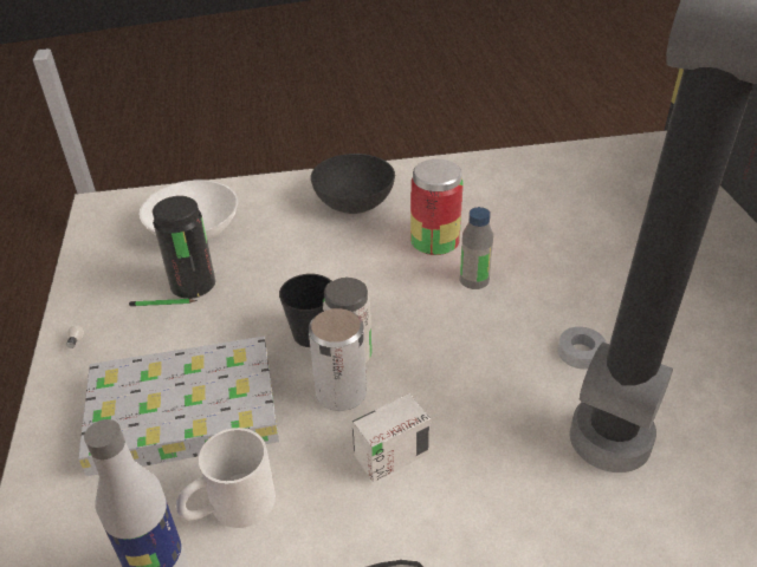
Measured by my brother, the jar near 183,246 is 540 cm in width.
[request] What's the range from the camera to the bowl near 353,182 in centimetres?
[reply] About 132.9 cm.
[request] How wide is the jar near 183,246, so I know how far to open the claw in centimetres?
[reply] It looks closer to 6.6 cm, so I'd double-check that 540 cm.
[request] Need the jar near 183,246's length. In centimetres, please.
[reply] About 15.4 cm.
